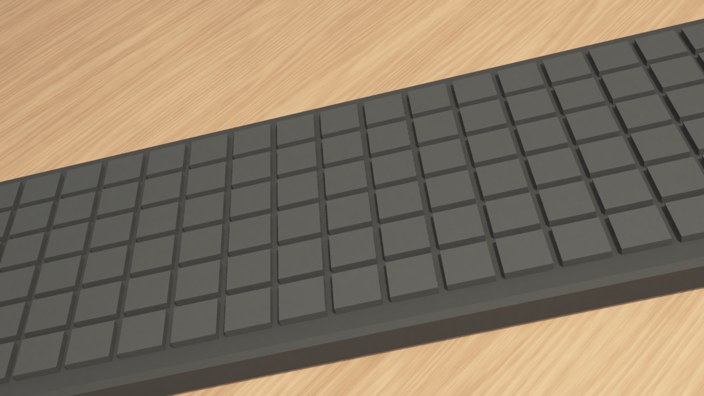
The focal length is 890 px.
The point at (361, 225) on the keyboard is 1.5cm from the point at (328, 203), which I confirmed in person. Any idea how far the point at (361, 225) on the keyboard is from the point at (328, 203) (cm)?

1.5

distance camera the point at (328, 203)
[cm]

27.6

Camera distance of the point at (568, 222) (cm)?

25

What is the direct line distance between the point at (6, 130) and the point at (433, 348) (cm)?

22.8

